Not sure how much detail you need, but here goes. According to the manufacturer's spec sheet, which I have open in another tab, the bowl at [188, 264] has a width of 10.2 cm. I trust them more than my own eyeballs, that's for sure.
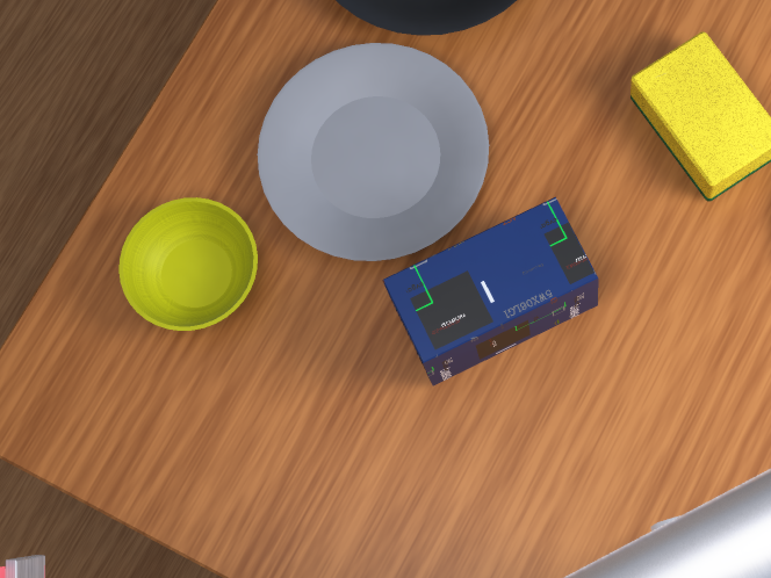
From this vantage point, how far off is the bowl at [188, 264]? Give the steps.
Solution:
Real span ≈ 10.2 cm (your figure)
Edge pixels: (125, 295), (251, 232)
Apparent span = √((251 − 125)² + (295 − 232)²) = 141 px
Focal length ≈ 1690 px
Distance from the camera = focal length × real span ÷ apparent span = 1690 × 10.2 ÷ 141 = 122.3 cm
